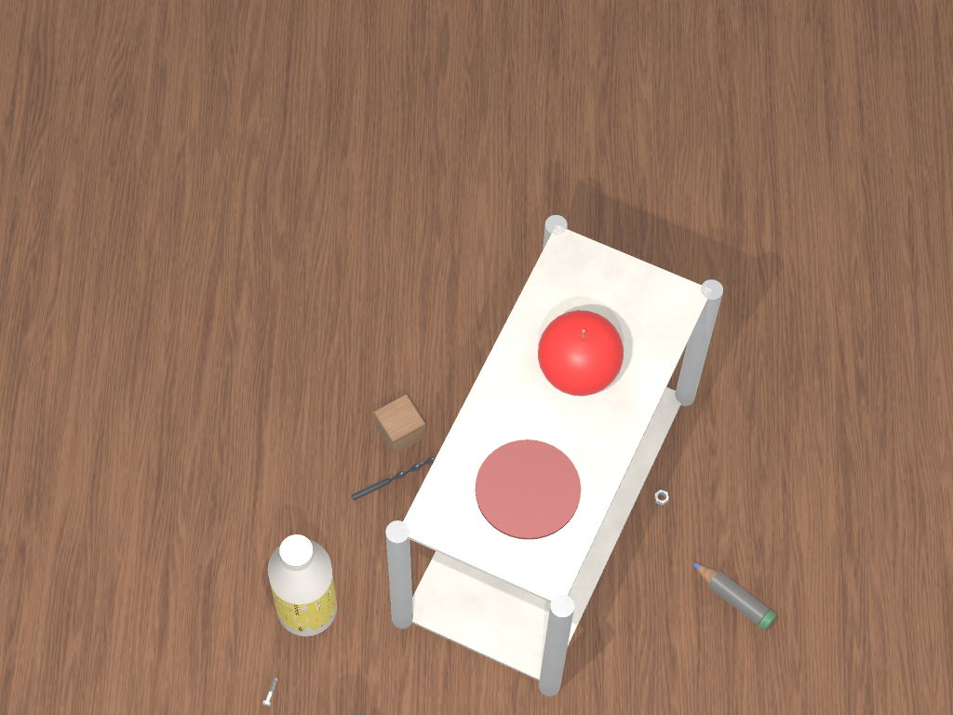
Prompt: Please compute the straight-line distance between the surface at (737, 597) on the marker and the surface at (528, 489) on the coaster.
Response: roughly 31 cm

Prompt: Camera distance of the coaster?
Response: About 184 cm.

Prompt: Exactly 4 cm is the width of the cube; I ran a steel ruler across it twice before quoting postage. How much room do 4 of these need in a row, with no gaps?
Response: It works out to 16 cm.

